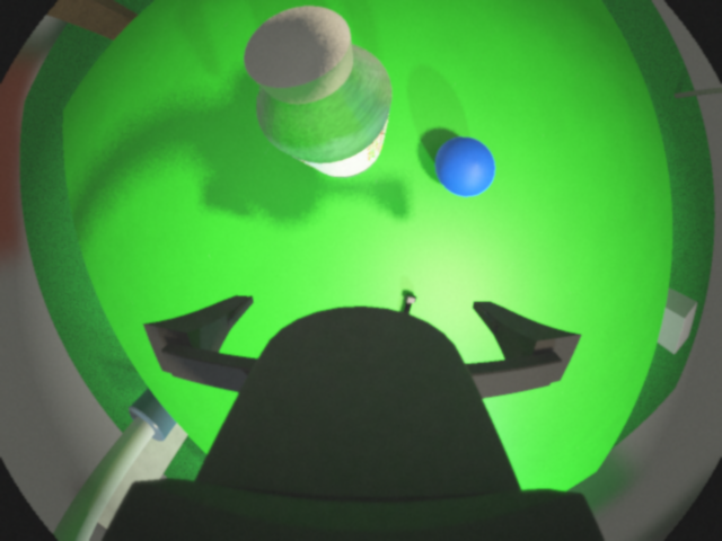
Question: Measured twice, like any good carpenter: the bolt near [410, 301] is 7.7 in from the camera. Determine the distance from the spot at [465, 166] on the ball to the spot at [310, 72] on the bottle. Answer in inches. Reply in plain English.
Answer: As the crow flies, the spot at [465, 166] on the ball to the spot at [310, 72] on the bottle is 4.6 in.

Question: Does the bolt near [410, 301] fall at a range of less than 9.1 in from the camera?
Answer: yes

